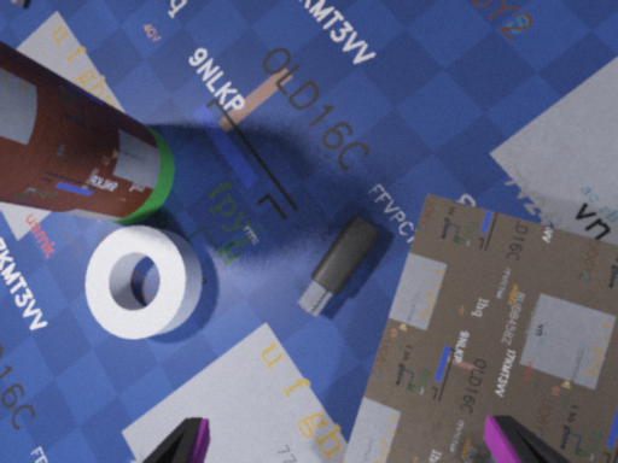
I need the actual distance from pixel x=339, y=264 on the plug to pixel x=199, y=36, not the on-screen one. Approximately 16.6 centimetres.
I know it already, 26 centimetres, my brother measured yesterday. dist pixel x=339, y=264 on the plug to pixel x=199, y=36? Straight line: 26 centimetres.
